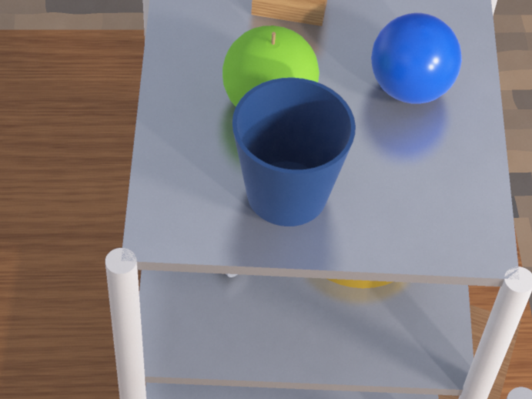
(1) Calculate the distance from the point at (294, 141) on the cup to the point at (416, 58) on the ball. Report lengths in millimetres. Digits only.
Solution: 106
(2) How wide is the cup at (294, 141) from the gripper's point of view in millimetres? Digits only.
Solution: 77
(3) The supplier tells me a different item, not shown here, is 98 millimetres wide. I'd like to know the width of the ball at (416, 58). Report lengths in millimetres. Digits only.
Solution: 66
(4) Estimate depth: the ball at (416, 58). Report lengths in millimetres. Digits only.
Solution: 907
